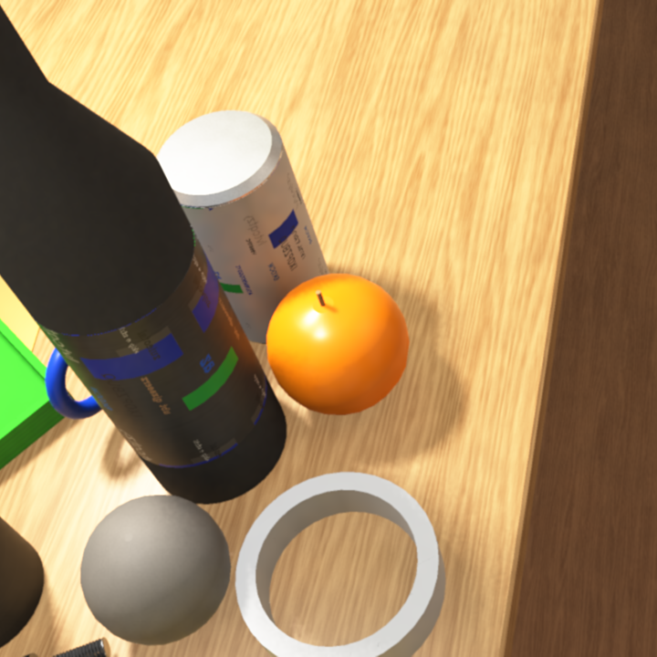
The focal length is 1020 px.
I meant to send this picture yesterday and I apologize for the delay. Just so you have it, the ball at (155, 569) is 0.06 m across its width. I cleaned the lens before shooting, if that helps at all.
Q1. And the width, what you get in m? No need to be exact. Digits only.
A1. 0.06

